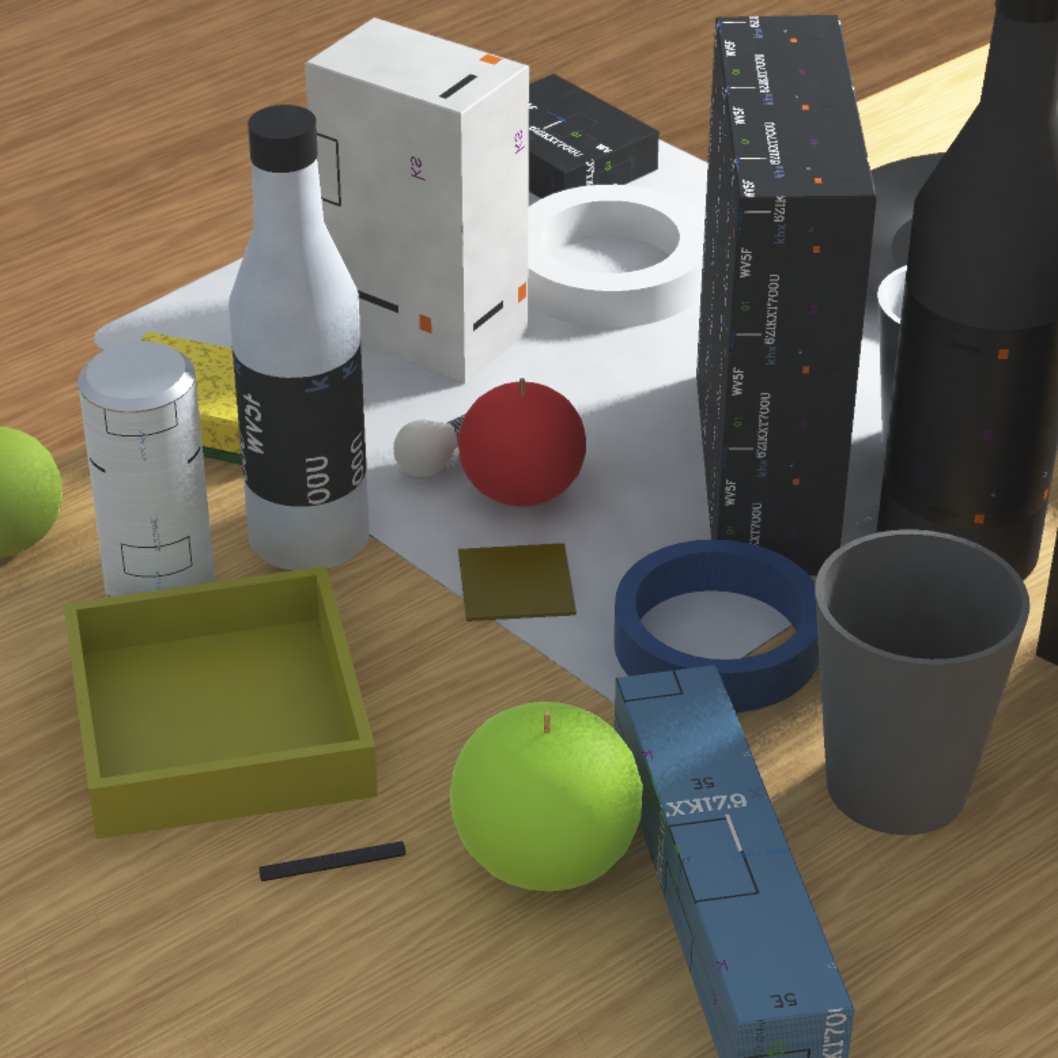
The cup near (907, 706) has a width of 74 mm.
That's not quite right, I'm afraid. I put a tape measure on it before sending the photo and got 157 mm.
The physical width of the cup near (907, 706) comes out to 157 mm.
